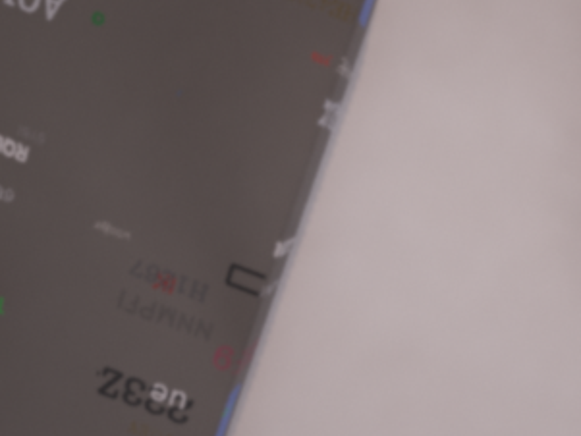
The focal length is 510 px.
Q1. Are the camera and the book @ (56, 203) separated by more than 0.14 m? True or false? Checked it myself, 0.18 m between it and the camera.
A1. true

